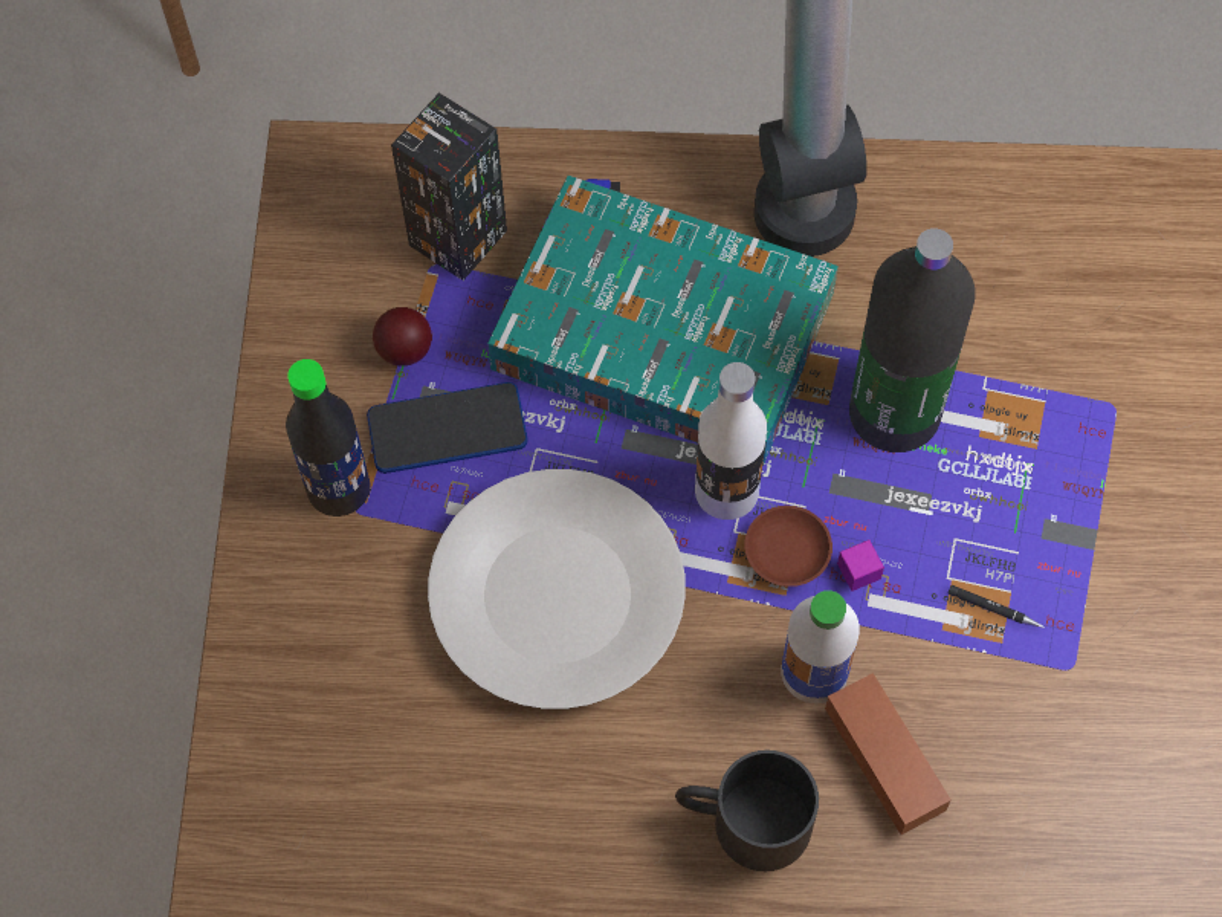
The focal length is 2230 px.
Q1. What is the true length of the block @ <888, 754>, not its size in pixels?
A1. around 0.14 m

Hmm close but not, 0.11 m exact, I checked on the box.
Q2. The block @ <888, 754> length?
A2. 0.11 m

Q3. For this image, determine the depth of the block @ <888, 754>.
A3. around 1.57 m

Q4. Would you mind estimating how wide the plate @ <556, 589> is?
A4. around 0.19 m

